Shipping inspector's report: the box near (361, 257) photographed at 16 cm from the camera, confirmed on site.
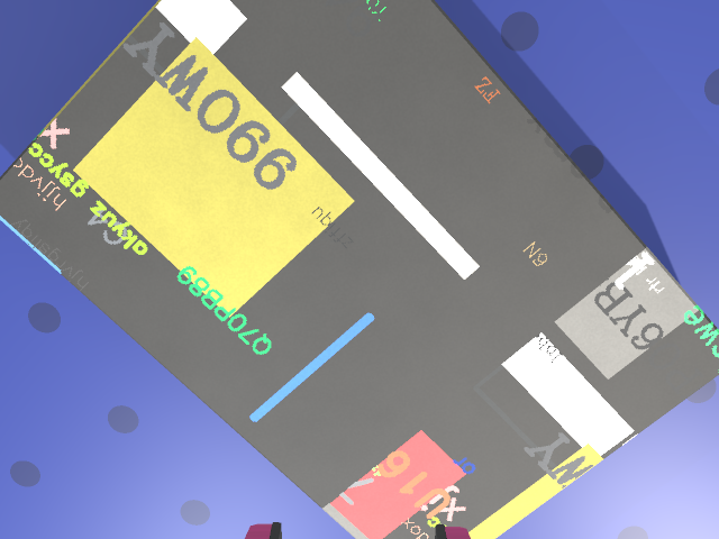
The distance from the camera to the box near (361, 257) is 16 cm.
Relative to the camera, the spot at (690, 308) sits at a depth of 16.2 cm.
